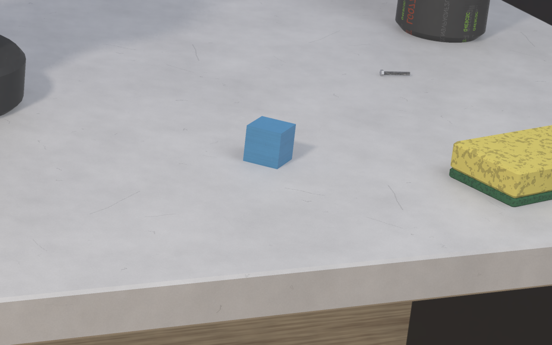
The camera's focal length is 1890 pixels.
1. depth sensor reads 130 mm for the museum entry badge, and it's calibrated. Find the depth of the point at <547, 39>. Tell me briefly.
Maybe 1639 mm.
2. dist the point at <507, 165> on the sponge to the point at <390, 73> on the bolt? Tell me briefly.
Roughly 266 mm.
